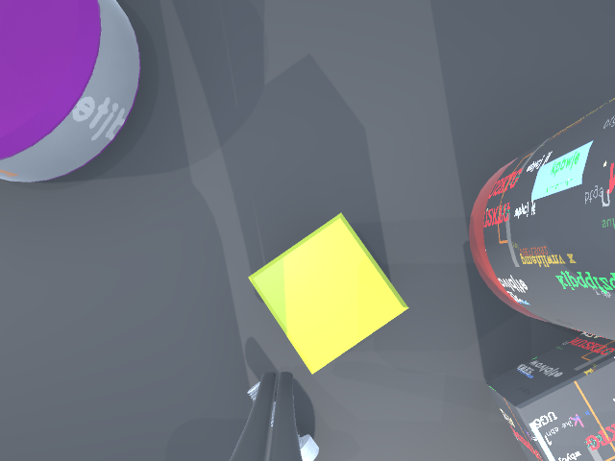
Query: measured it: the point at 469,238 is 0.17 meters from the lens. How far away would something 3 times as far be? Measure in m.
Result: 0.51 metres
